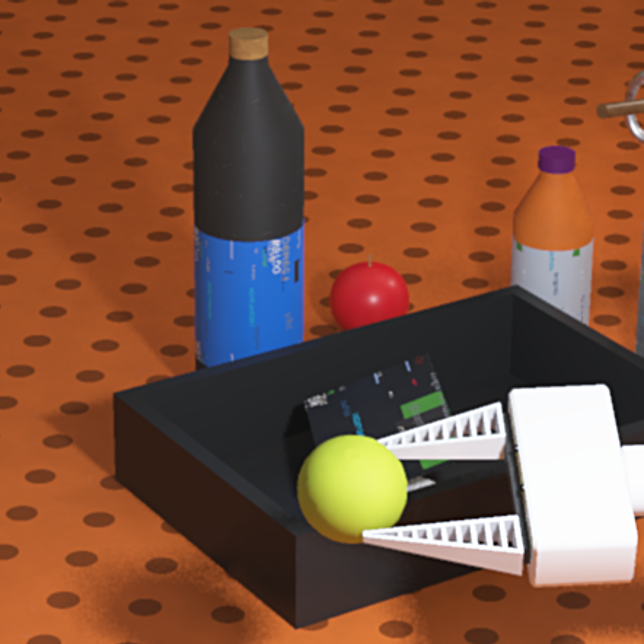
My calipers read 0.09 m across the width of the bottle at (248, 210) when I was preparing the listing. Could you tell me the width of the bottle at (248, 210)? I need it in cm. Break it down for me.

Actual span ≈ 9.0 cm (given)
So the width is 9.0 cm.
